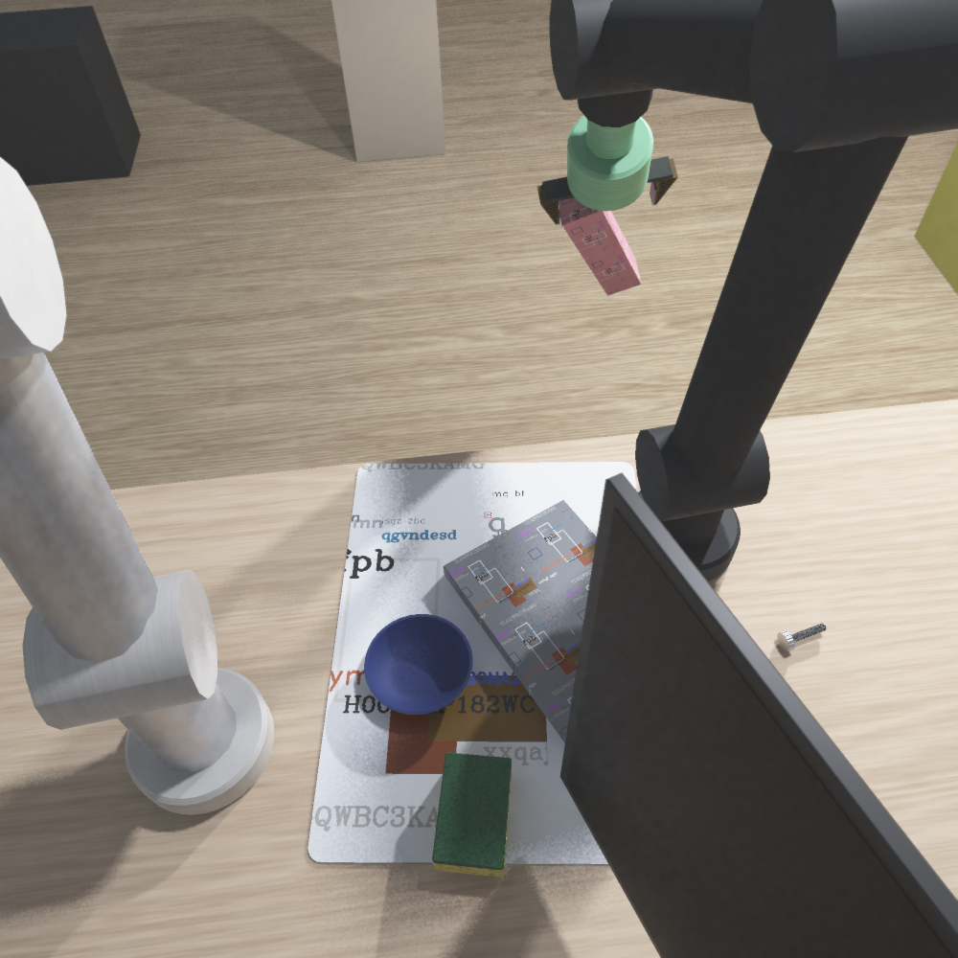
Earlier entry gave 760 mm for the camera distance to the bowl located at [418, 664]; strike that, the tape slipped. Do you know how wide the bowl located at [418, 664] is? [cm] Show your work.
Depth ≈ 75.9 cm
Endpoints: (364, 664), (471, 664)
Size in the image = 471 − 364 = 107 px
Focal length ≈ 820 px
Real size = depth × size in the image / focal length = 75.9 × 107 / 820 = 9.9 cm
